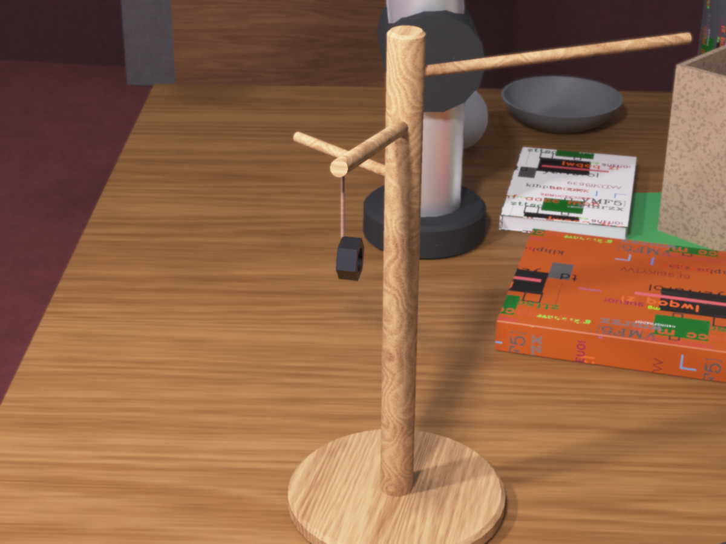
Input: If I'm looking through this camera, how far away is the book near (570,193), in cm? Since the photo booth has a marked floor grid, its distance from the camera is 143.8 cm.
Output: From what you told me, 143.8 cm.
